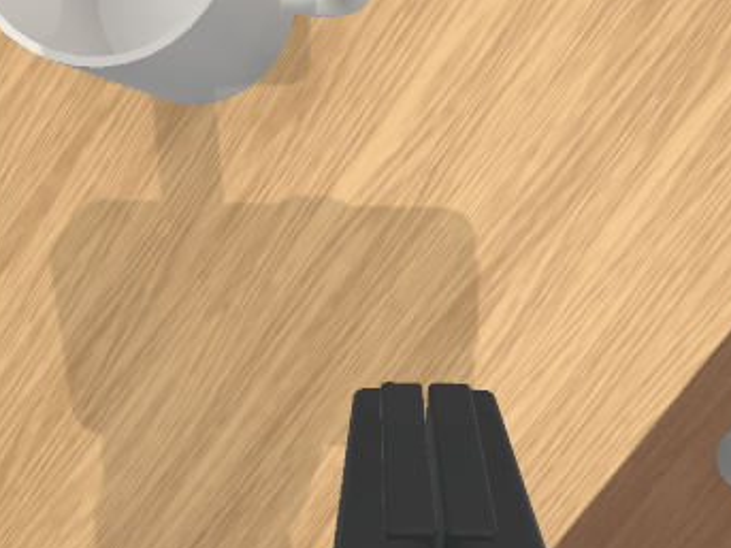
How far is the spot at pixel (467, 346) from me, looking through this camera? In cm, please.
The camera is 32.9 centimetres from the spot at pixel (467, 346).
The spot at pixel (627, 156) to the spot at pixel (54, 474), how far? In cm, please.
Approximately 29.5 centimetres.
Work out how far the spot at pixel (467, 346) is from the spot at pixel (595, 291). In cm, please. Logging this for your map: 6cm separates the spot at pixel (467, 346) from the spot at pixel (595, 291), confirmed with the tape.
I get 6 centimetres.
